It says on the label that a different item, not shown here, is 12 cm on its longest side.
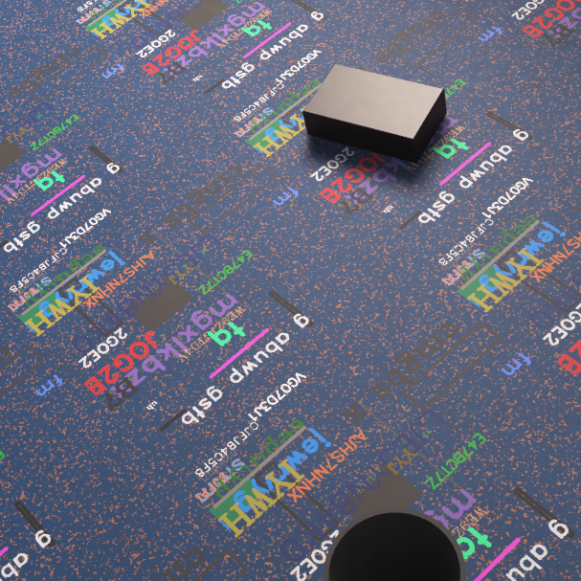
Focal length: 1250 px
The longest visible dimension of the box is 10.2 cm.
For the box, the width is 6.3 cm.
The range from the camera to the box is 97.1 cm.
